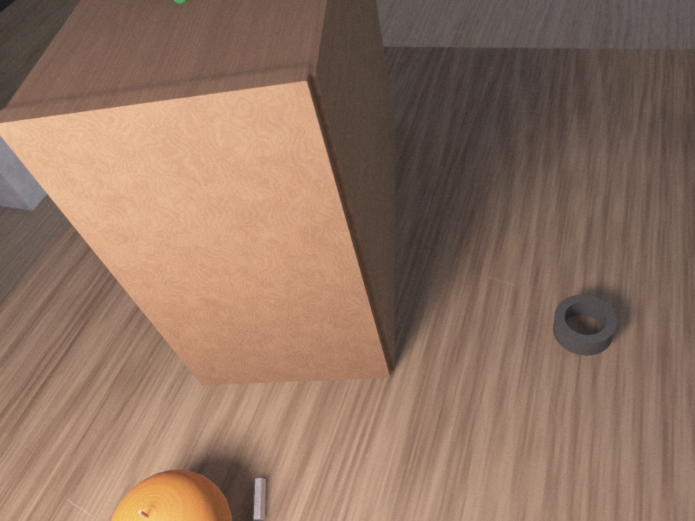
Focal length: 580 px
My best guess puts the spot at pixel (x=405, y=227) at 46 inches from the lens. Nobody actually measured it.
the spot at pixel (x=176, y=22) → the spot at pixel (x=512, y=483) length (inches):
15
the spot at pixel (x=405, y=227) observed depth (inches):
23.7
